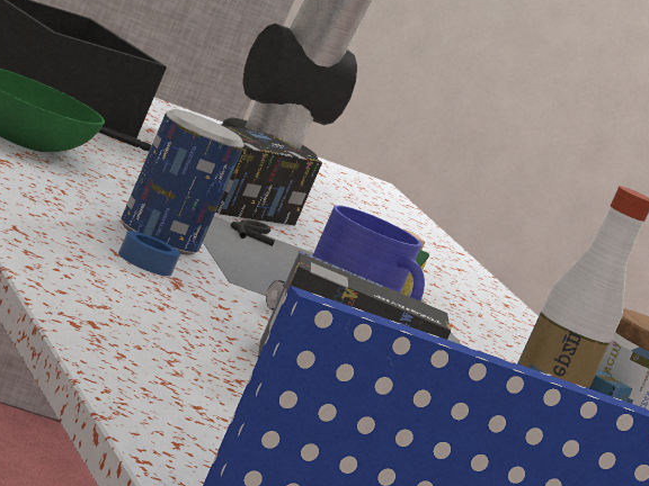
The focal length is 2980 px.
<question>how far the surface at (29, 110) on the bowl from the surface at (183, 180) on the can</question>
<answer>Approximately 0.7 feet.</answer>
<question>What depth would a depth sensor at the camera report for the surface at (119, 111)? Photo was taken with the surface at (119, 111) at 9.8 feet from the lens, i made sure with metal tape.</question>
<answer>9.8 feet.</answer>
